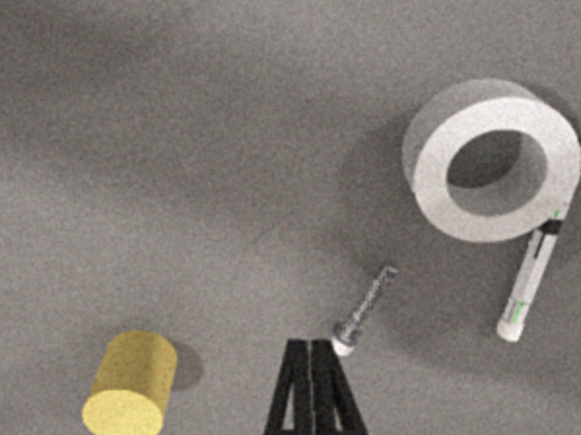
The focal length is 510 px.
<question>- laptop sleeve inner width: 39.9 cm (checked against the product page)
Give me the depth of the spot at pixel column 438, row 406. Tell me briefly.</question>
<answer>25.2 cm, roughly.</answer>
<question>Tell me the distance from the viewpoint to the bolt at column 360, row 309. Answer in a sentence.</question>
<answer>Its depth is about 21 cm.</answer>
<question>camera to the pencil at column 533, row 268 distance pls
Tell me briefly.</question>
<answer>About 19.9 cm.</answer>
